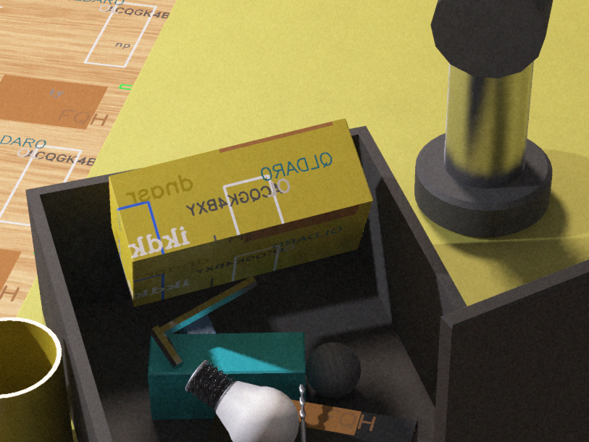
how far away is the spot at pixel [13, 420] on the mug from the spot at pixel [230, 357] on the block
16.8 cm.

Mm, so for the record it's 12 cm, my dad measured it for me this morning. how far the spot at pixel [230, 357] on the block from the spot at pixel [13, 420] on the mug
12 cm.

